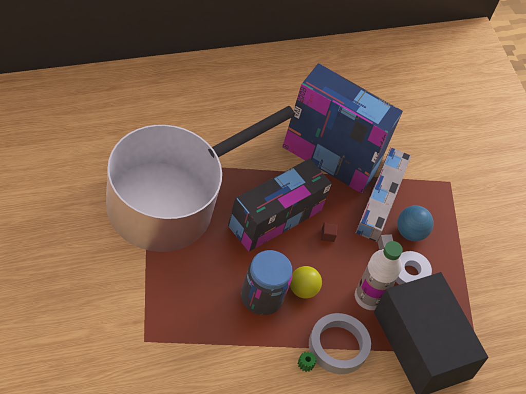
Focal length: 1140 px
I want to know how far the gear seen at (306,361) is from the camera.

I'd say 1.96 m.

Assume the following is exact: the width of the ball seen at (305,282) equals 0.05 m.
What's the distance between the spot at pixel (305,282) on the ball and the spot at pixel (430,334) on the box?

Straight line: 0.21 m.

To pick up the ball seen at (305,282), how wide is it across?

0.05 m wide.

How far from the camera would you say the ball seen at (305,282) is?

That's 1.84 m.

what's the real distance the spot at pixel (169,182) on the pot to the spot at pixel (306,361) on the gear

I get 0.39 m.

